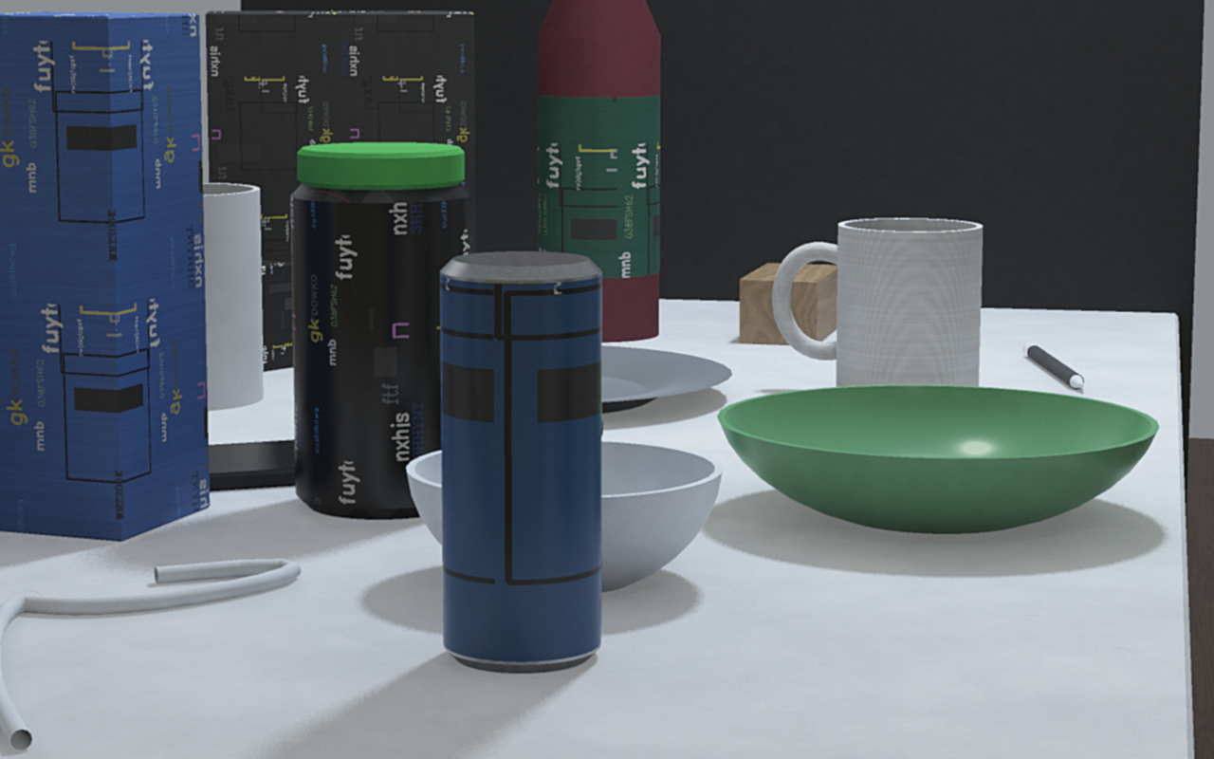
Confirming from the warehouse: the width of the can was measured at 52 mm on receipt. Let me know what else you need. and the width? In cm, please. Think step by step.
Actual size ≈ 5.2 cm (given)
So the width is 5.2 cm.
